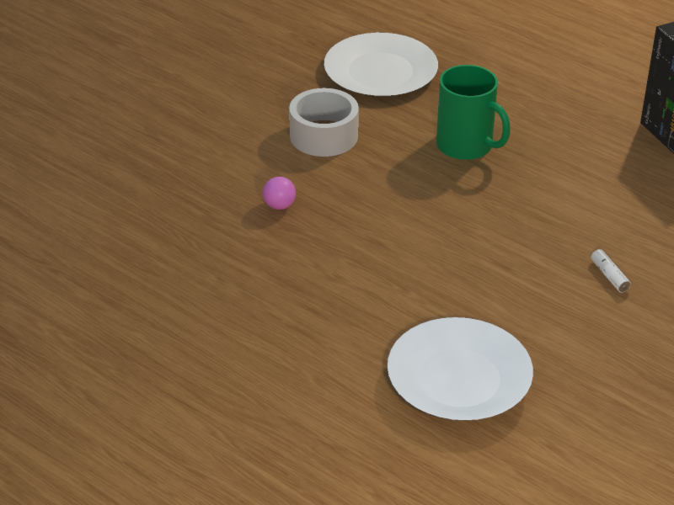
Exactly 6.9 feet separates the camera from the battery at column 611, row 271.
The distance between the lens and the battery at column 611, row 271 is 6.9 feet.
